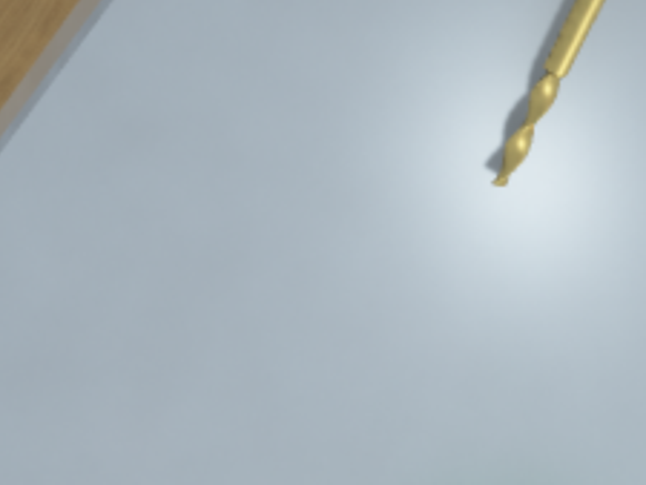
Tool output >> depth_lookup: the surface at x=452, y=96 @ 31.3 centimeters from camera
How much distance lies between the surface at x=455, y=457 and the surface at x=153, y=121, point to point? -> 16 centimeters.
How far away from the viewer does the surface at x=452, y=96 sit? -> 31.3 centimeters.
